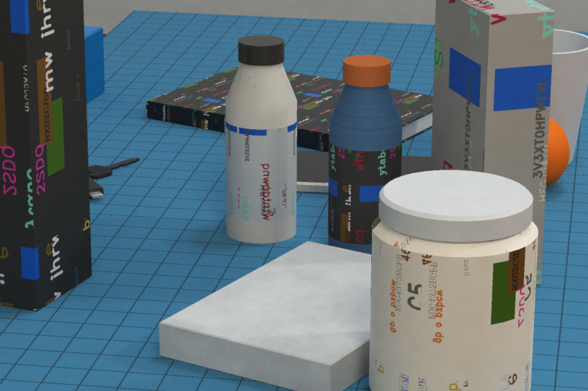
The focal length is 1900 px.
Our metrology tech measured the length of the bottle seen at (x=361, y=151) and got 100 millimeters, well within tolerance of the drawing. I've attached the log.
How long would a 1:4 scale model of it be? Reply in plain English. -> That comes to 25 millimeters.
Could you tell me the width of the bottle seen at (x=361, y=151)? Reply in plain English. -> 37 millimeters
